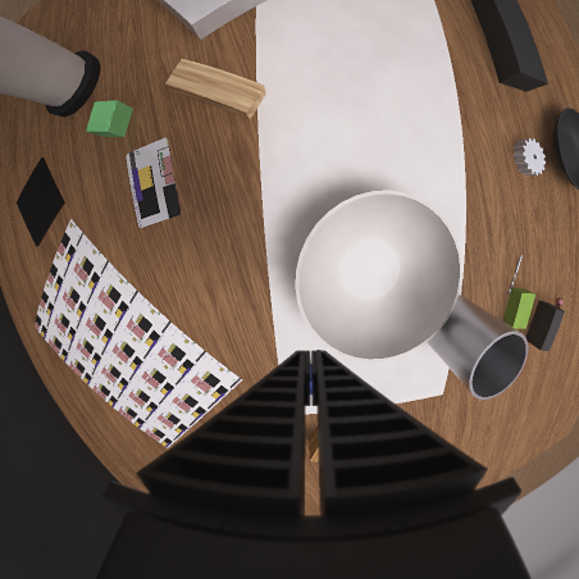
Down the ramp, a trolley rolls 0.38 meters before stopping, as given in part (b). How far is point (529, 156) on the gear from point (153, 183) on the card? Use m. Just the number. 0.43
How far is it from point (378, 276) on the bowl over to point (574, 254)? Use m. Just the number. 0.354
